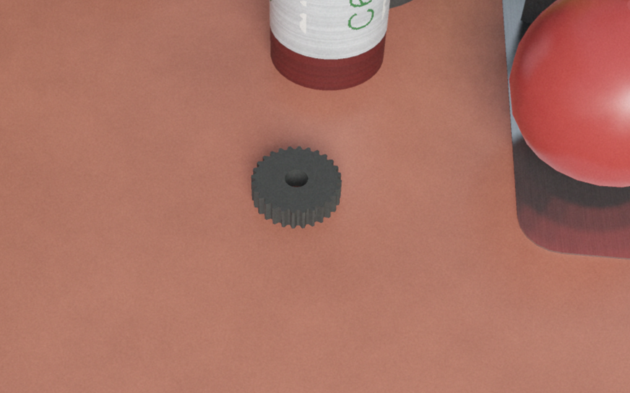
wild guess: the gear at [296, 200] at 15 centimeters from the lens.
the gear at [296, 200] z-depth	29 centimeters.
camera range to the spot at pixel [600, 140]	27 centimeters.
